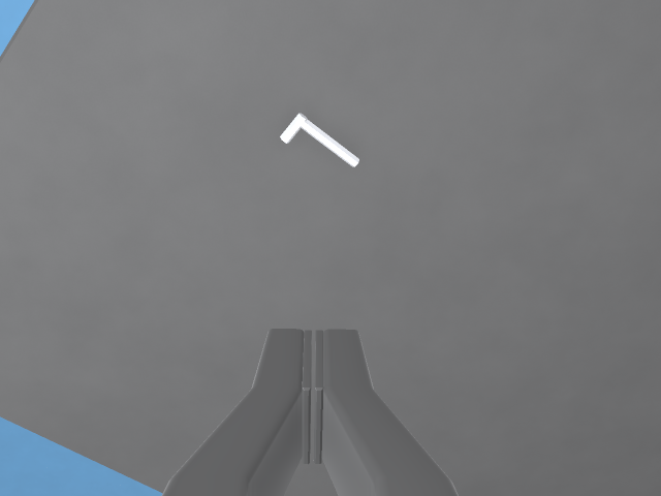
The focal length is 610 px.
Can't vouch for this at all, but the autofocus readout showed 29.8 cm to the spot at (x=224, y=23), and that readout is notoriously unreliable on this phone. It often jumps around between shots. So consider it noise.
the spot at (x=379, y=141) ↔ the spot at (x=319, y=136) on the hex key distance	3.8 cm
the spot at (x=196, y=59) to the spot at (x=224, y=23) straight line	2.6 cm
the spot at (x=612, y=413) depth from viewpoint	50.7 cm
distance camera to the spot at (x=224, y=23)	33.5 cm
